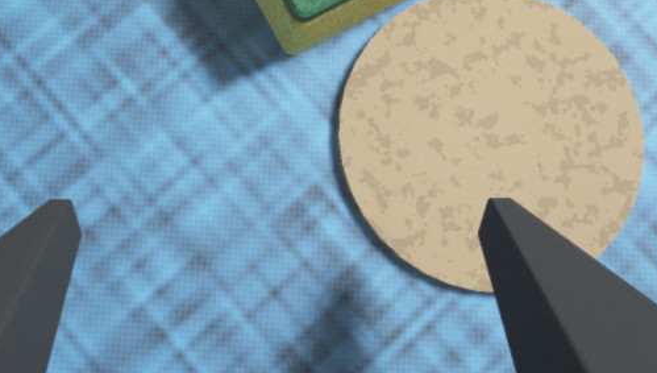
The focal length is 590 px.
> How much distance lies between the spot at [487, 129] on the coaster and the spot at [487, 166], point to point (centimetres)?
Just about 1 centimetre.
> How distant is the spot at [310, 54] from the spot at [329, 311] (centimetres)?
That's roughly 7.2 centimetres.
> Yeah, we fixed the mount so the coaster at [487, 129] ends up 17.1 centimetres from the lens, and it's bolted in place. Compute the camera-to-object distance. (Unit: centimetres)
You said it's 17.1 centimetres.
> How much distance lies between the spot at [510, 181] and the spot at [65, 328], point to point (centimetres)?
Straight line: 12.7 centimetres.
